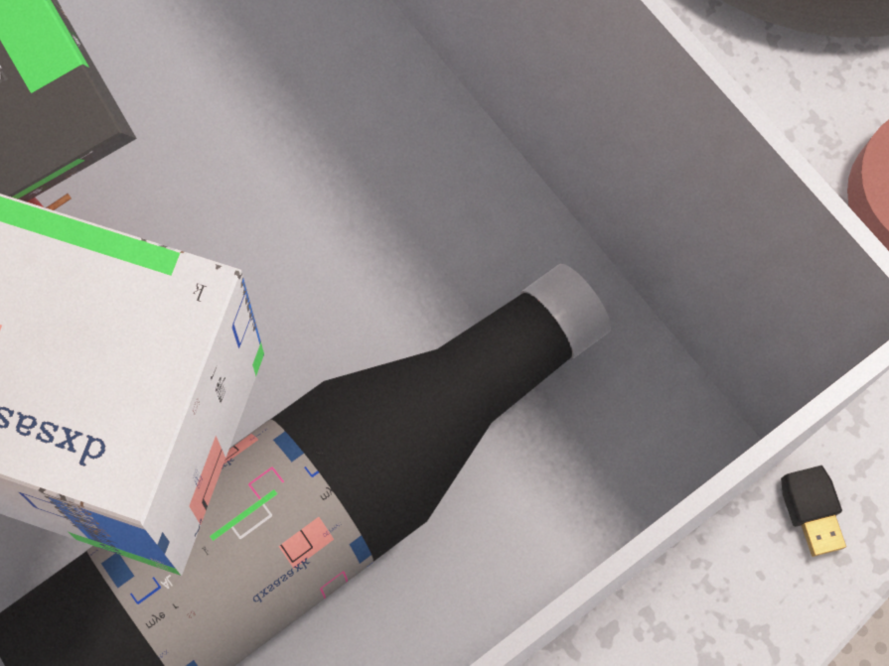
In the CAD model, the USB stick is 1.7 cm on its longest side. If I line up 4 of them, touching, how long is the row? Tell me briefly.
That comes to 6.8 cm.
